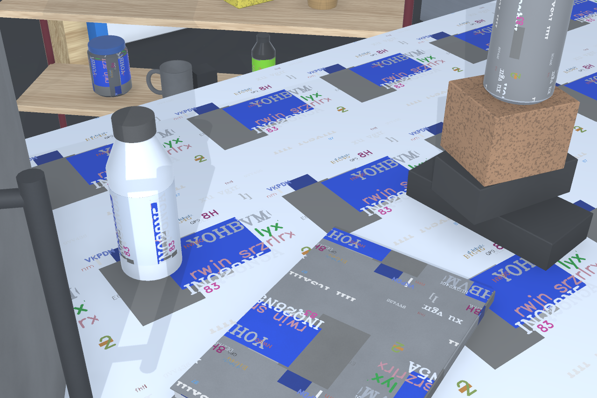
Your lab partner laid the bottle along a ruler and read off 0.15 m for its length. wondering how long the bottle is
0.15 m
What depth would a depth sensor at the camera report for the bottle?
0.596 m
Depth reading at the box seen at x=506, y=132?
0.62 m
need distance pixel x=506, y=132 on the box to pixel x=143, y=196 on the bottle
0.298 m
